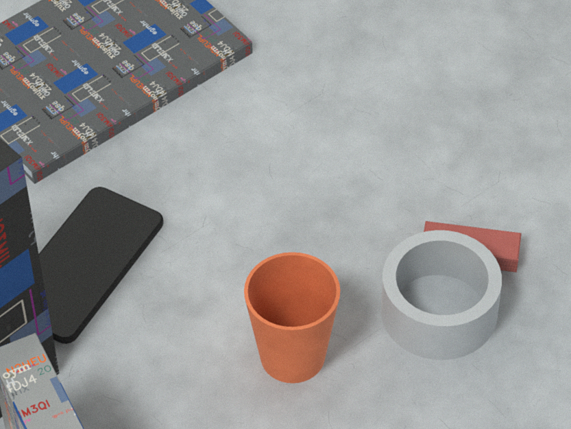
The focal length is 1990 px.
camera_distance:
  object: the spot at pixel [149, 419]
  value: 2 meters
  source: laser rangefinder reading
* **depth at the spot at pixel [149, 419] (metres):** 2
